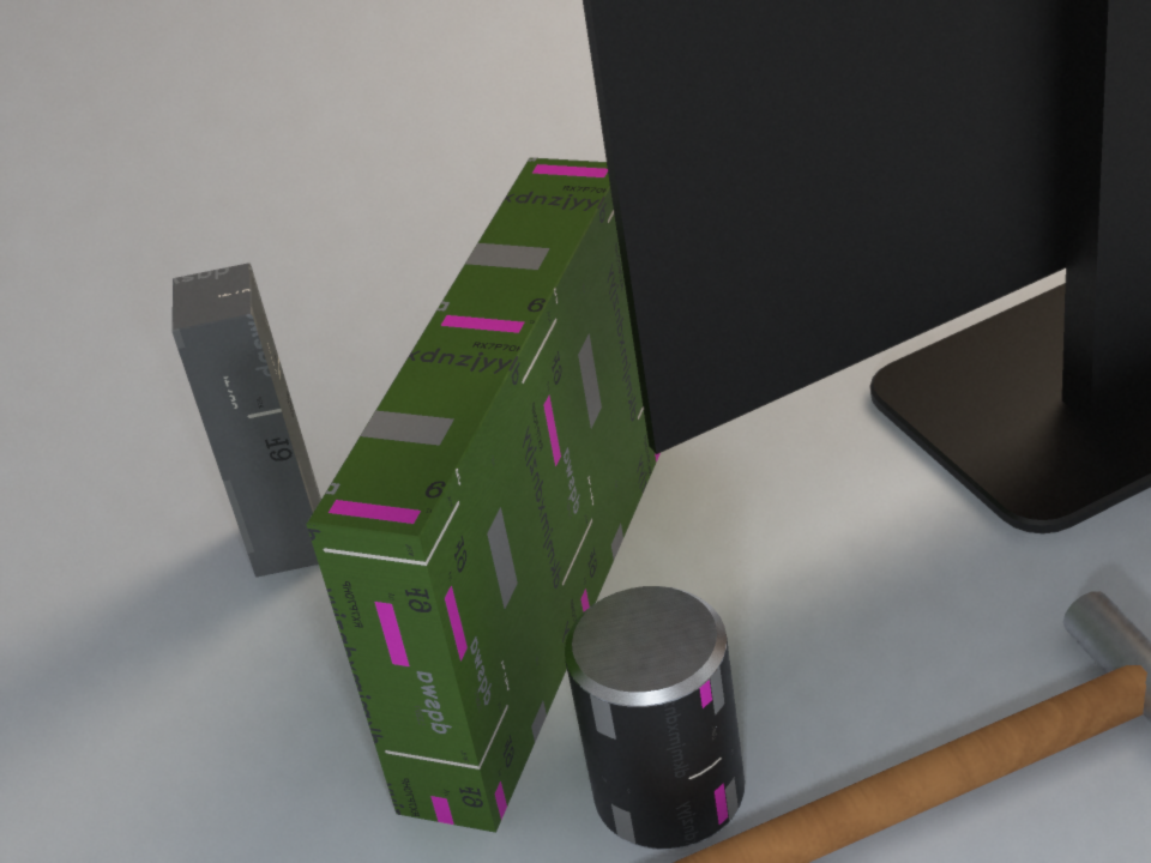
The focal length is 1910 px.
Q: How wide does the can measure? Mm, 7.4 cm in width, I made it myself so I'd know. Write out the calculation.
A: Actual size: about 7.4 cm (given)
Answer: 7.4 cm
